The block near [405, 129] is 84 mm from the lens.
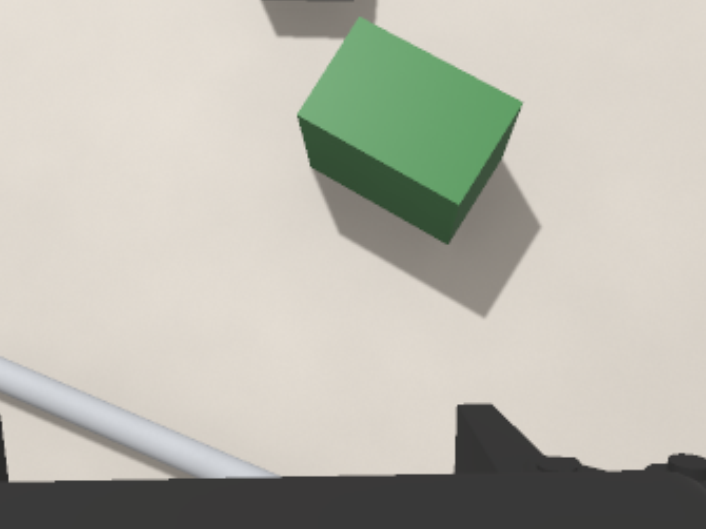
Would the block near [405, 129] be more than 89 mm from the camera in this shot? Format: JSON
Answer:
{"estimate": false}
